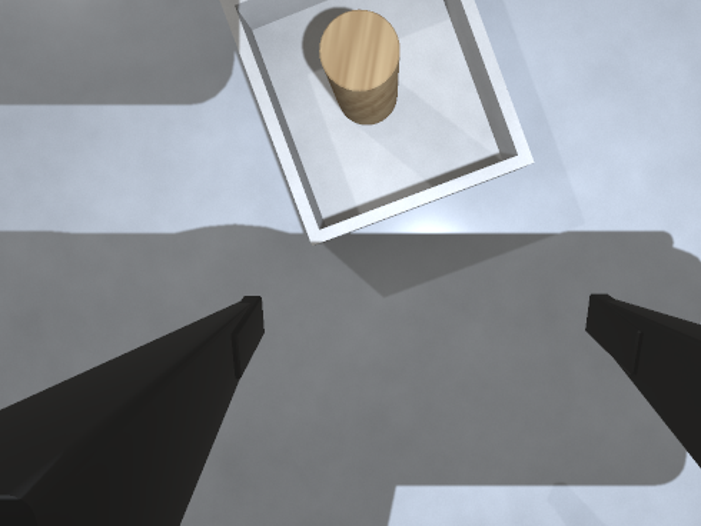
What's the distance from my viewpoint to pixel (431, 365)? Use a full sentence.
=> Measured from the camera, pixel (431, 365) is 25.2 cm away.
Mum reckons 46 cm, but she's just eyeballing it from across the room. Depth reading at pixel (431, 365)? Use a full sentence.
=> Measured from the camera, pixel (431, 365) is 25.2 cm away.
